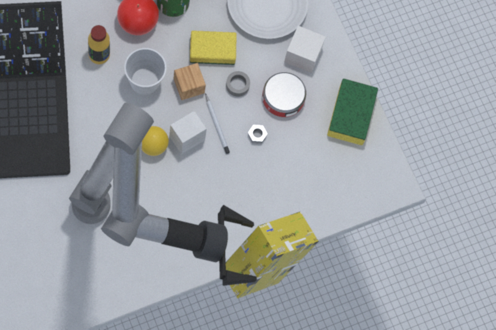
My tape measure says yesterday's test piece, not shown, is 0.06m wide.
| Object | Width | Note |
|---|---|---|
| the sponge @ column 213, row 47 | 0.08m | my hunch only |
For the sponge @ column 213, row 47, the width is 0.09m.
